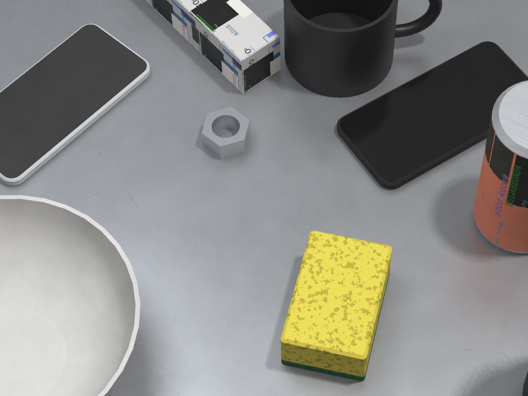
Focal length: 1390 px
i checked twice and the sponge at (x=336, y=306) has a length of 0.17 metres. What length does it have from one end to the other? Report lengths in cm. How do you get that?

Physical size ≈ 17.0 cm (your figure)
So the length is 17.0 cm.
